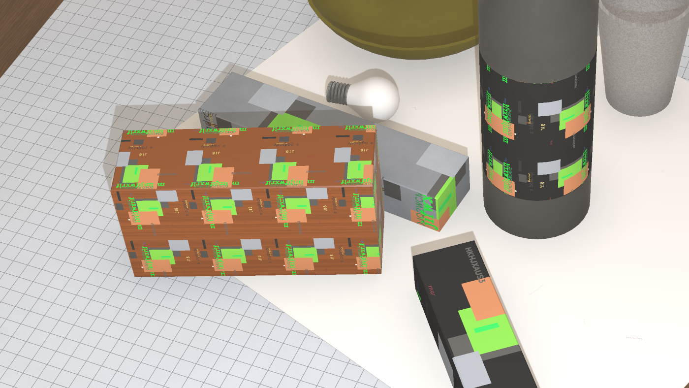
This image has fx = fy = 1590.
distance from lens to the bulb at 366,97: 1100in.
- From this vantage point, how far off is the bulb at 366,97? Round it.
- I think there's been a mix-up: it looks like 47in, not 1100in.
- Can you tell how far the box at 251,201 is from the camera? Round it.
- 42in
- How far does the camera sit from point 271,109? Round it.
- 46in
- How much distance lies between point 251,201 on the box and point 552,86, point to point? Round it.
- 8in
